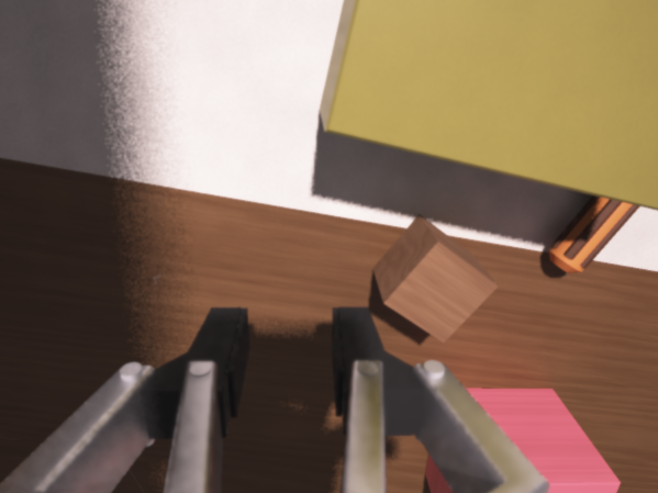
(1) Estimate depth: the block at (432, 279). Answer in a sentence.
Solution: The distance between the lens and the block at (432, 279) is 6.4 inches.
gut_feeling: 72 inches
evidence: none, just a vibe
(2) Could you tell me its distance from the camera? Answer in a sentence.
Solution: The camera sees the block at (432, 279) at a depth of 6.4 inches.
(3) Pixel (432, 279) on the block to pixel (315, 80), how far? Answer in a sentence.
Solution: Pixel (432, 279) on the block and pixel (315, 80) are 3.1 inches apart.
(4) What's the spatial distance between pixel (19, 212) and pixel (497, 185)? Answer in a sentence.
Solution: Pixel (19, 212) and pixel (497, 185) are 7 inches apart.
